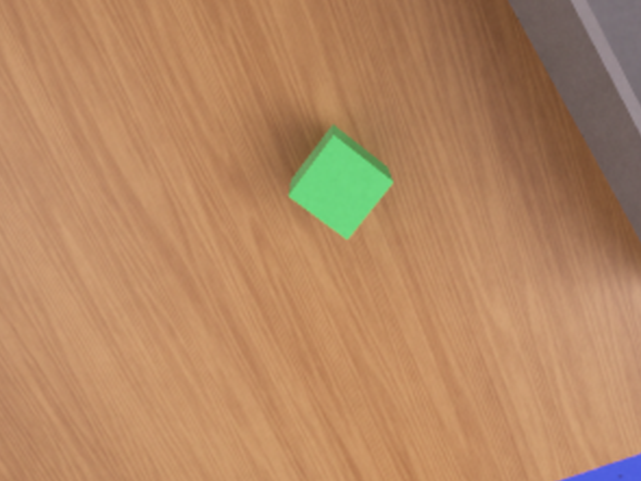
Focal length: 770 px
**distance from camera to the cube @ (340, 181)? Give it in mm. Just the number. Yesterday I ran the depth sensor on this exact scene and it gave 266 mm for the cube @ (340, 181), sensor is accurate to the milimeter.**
266

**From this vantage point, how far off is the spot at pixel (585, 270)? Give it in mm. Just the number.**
301

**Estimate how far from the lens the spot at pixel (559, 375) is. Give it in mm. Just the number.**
314

